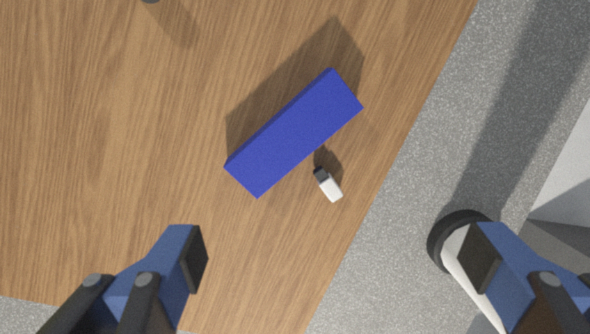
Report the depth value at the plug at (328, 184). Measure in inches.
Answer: 12
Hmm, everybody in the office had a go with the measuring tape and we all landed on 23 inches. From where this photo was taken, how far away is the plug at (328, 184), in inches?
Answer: 23
